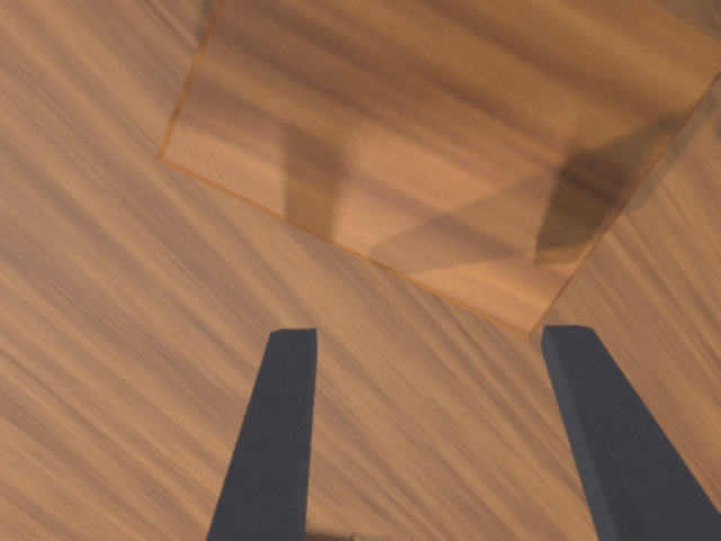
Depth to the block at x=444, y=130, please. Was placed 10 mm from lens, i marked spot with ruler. Roughly 10.5 centimeters. The 10 mm figure must have the wrong number or unit.
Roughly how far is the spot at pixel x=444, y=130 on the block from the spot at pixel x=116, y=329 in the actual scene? 10.3 centimeters
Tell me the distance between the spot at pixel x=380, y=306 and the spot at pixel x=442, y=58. 7.3 centimeters
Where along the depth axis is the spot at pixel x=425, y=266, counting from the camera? 11.5 centimeters
